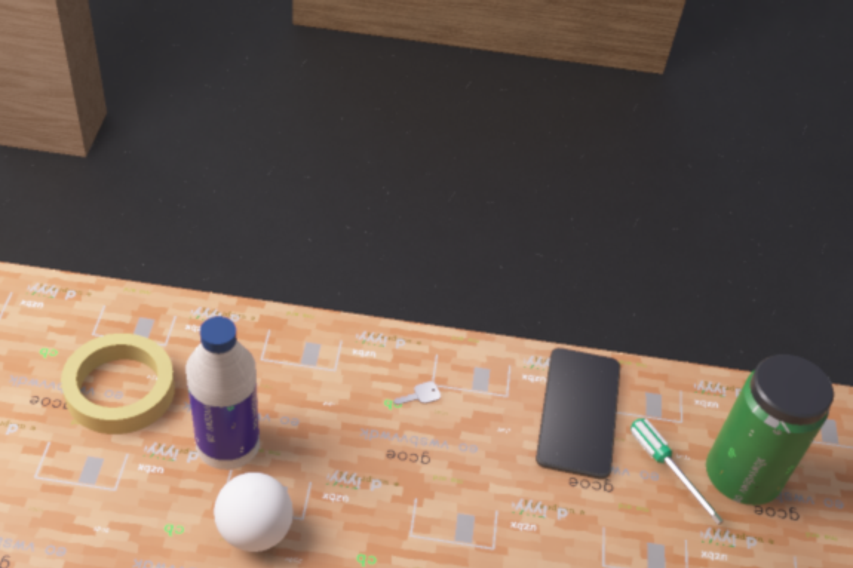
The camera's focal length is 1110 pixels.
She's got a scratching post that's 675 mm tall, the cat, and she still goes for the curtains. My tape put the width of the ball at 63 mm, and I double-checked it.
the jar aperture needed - 69 mm.
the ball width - 63 mm.
